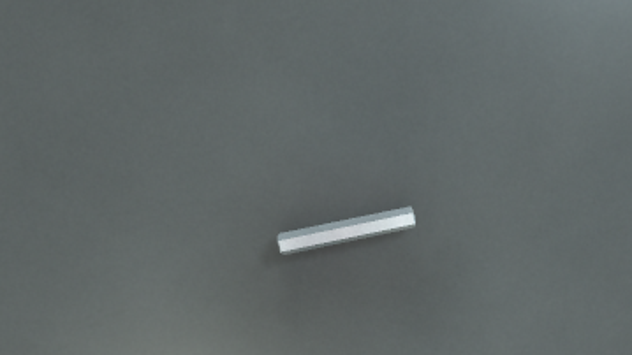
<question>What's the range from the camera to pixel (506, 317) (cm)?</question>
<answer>About 14.1 centimetres.</answer>
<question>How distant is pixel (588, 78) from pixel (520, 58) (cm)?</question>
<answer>That's roughly 2.5 centimetres.</answer>
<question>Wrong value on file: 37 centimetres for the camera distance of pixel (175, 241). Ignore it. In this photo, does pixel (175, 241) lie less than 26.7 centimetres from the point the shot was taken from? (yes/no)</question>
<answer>yes</answer>
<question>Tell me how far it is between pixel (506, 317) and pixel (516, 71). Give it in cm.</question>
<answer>Just about 8.4 centimetres.</answer>
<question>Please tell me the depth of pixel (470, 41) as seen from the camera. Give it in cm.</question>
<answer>Close to 13.7 centimetres.</answer>
